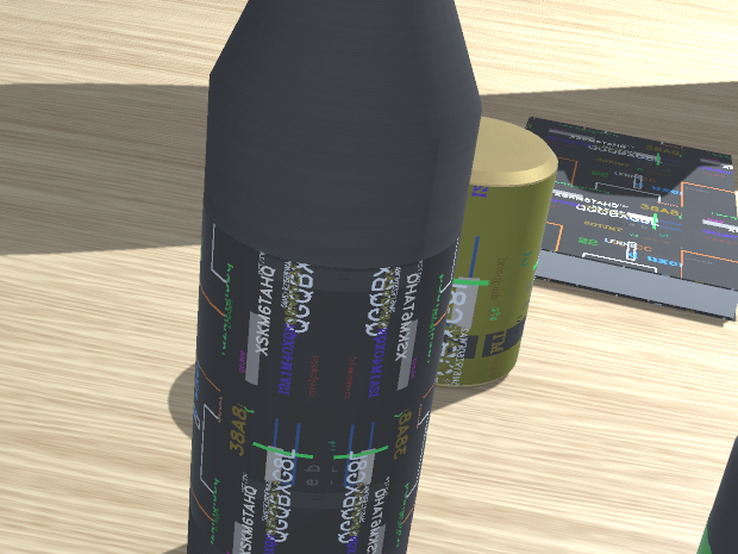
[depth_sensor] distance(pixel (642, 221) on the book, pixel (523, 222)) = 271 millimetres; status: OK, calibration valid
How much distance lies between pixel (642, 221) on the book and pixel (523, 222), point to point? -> Straight line: 271 millimetres.
